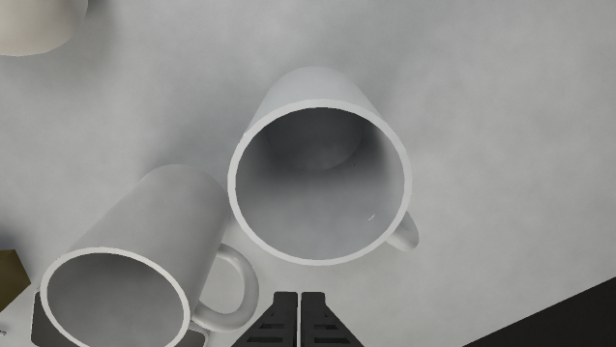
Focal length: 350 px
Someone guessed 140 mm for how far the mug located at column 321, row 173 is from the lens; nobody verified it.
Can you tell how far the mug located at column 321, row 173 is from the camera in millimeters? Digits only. 237
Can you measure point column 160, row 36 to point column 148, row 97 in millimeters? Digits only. 39
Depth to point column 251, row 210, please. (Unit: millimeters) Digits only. 155
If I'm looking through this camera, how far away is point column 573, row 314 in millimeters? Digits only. 1316
